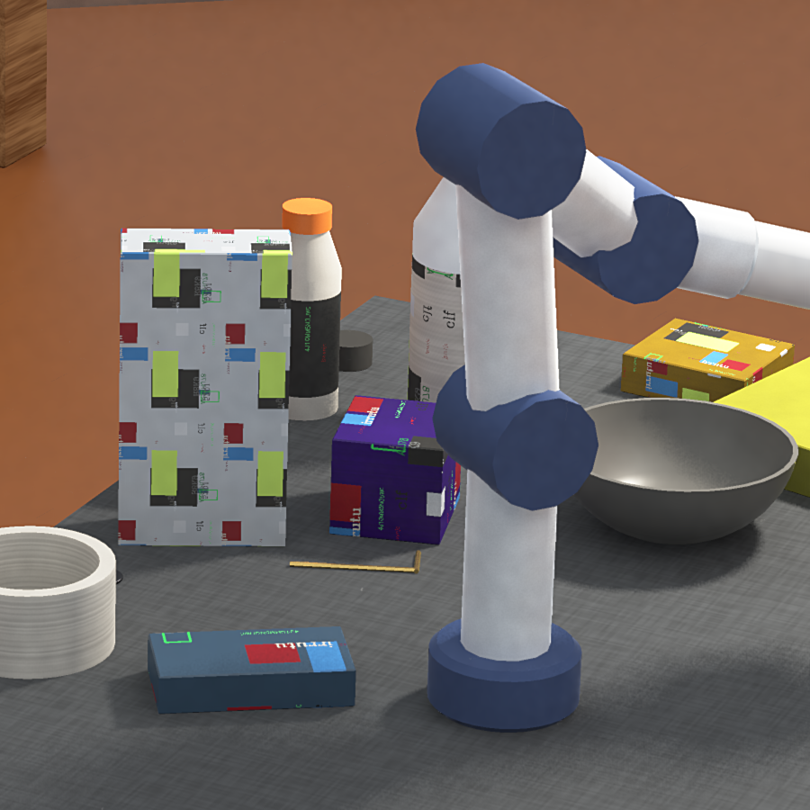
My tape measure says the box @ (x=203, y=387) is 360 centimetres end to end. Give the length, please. About 18 centimetres, going by the photo. Is 360 centimetres a typo?
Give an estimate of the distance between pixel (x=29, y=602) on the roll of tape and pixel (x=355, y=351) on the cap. ~49 centimetres
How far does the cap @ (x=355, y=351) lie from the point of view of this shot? ~272 centimetres
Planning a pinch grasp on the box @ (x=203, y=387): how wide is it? ~9 centimetres
